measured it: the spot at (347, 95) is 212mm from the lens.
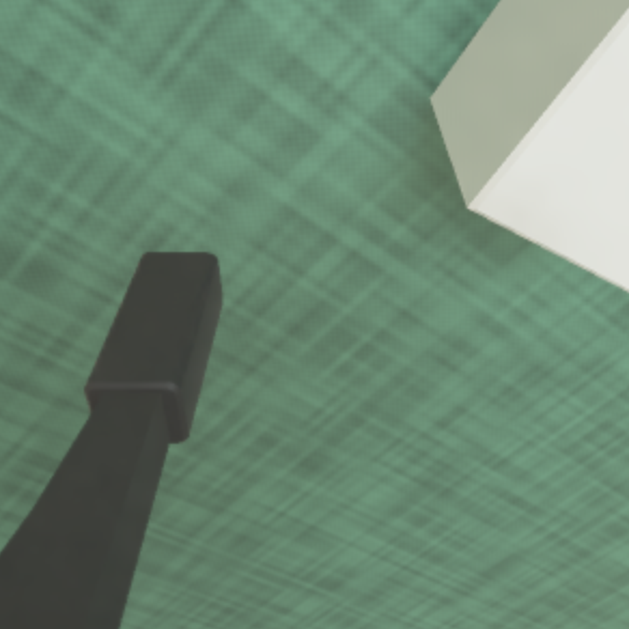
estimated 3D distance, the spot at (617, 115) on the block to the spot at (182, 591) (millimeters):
320
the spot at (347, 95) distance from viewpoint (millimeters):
212
